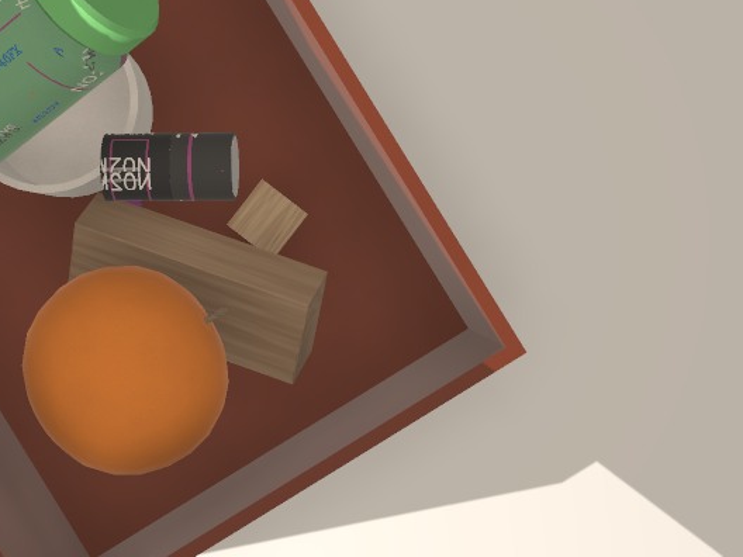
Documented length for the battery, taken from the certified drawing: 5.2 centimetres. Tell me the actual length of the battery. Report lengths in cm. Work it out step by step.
Actual span ≈ 5.2 cm (given)
So the length is 5.2 cm.
